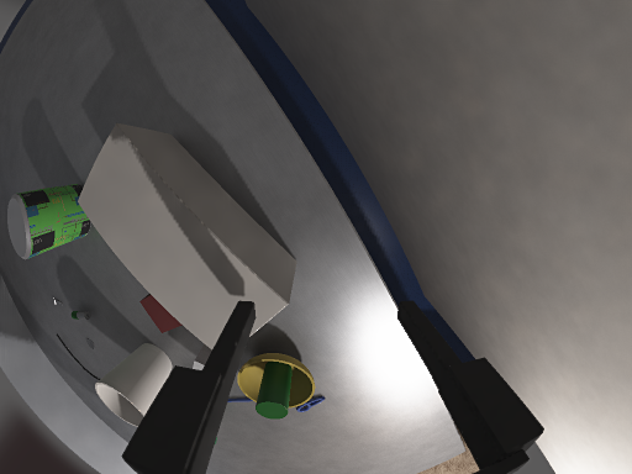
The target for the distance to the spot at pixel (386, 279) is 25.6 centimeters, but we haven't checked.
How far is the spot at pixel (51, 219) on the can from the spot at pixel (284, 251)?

Around 27.2 centimeters.

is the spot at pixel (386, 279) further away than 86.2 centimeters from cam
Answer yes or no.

Yes

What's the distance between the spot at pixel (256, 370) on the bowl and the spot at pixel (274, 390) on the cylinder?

Just about 6.2 centimeters.

